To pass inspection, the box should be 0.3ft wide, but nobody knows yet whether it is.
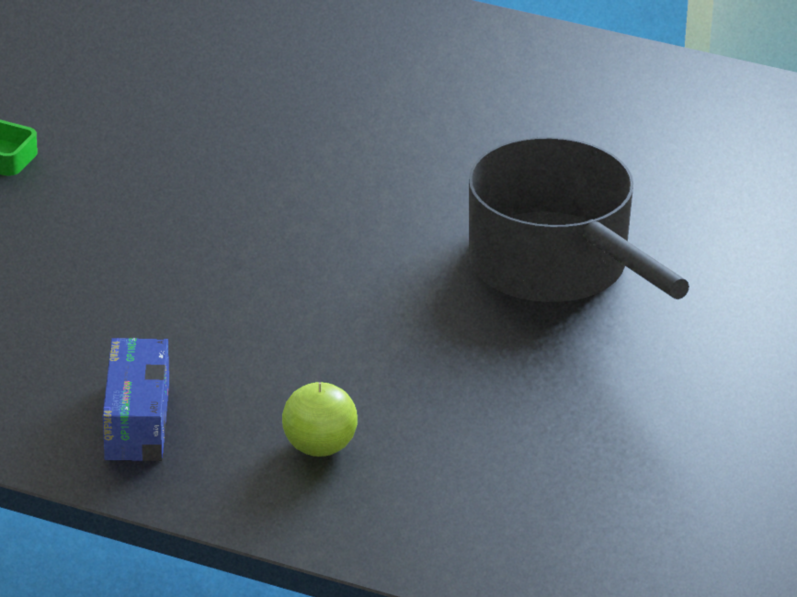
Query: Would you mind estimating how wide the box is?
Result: The box measures 0.2ft across.
